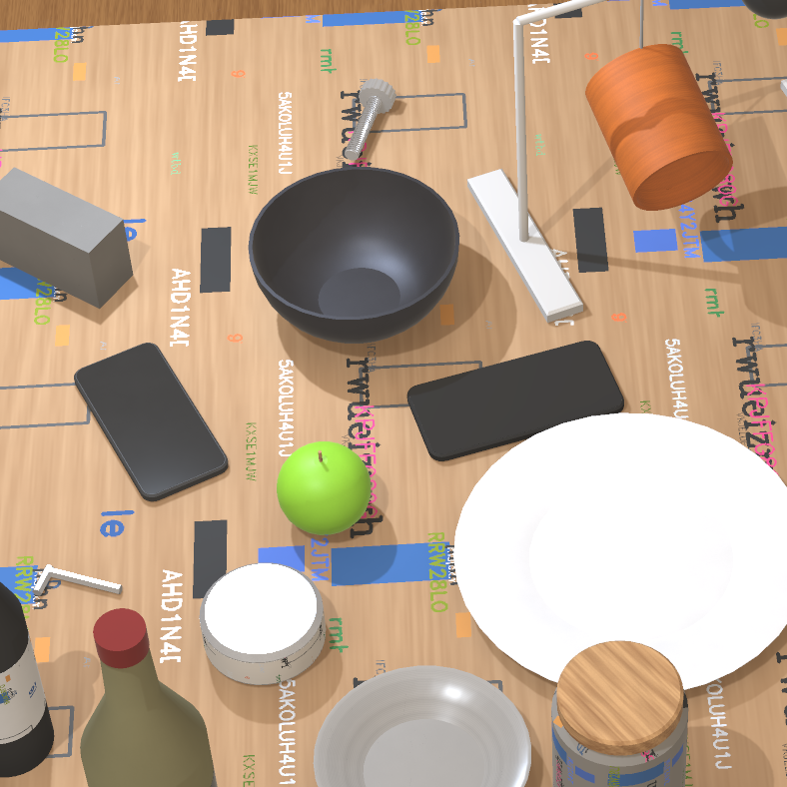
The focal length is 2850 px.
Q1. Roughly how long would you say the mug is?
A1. It measures roughly 0.13 m.

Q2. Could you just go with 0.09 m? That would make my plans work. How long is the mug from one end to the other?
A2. Approximately 0.13 m.

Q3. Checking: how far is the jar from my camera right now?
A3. Close to 1.77 m.

